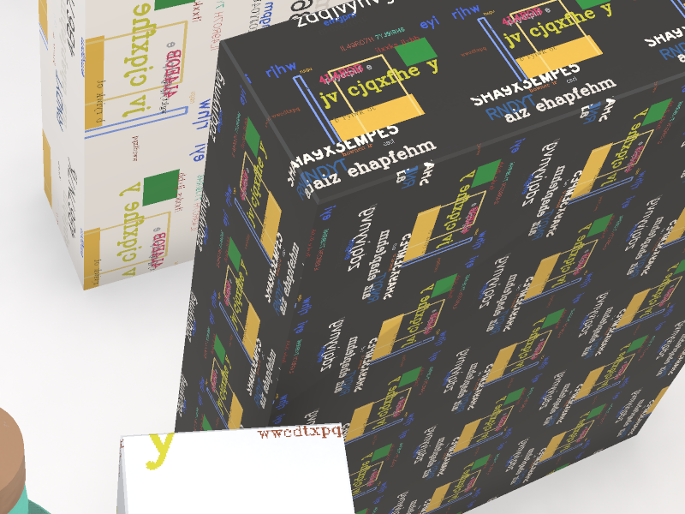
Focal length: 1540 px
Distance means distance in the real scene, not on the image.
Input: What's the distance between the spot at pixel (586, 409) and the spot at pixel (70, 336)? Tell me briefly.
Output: My estimate is 23 cm.
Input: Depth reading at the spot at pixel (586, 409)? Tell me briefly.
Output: About 63 cm.
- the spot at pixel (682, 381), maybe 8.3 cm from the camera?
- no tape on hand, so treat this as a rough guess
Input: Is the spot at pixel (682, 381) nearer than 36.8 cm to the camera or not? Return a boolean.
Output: false
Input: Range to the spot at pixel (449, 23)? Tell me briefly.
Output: Estimated at 41.7 cm.
